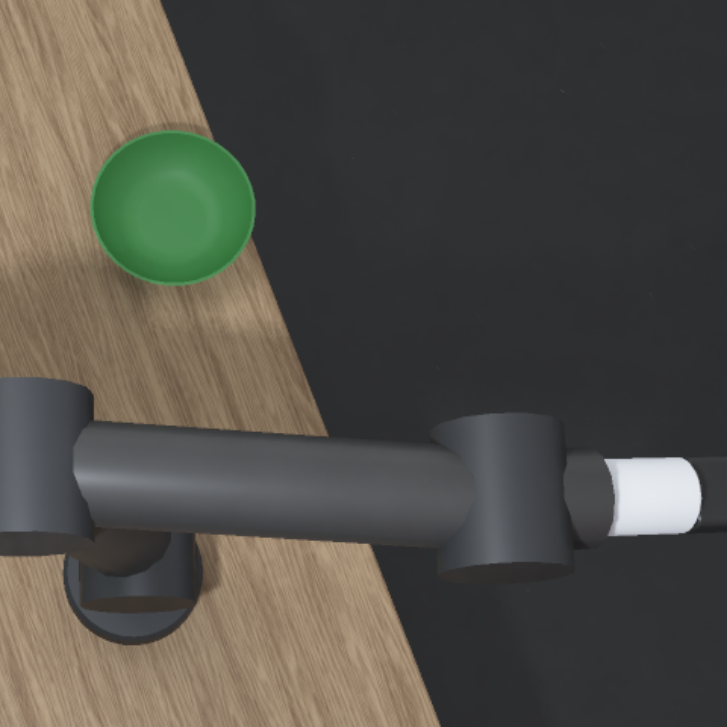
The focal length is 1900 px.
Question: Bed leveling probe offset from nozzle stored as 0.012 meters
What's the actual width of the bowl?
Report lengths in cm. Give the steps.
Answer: Depth ≈ 182.7 cm
Edges: (91, 208), (255, 208)
Size in the image = 255 - 91 = 164 px
Physical size = depth × size in the image / focal length = 182.7 × 164 / 1900 = 15.8 cm
